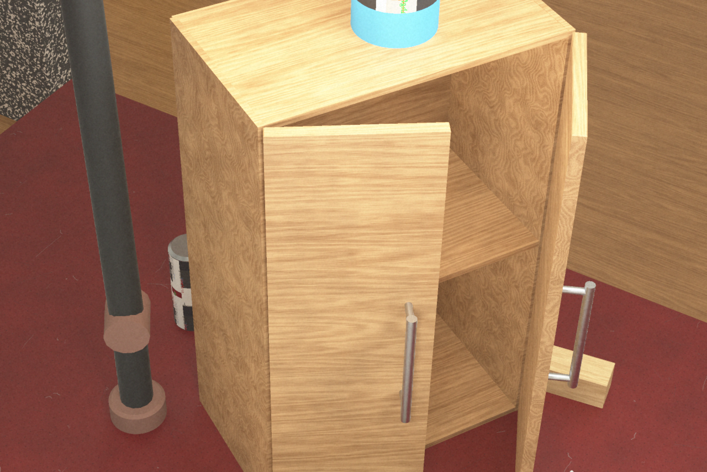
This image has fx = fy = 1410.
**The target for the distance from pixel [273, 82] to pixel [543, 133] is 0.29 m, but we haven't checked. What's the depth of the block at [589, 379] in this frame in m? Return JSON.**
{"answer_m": 1.77}

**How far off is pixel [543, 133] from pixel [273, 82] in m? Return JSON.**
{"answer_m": 0.33}

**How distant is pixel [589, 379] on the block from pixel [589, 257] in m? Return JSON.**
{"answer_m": 1.45}

